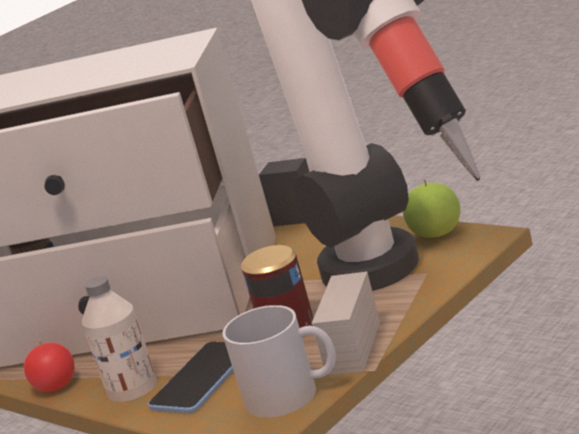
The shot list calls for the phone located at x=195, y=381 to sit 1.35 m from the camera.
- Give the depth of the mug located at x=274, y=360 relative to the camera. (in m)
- approximately 1.55 m
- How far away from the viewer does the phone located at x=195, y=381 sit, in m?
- approximately 1.69 m
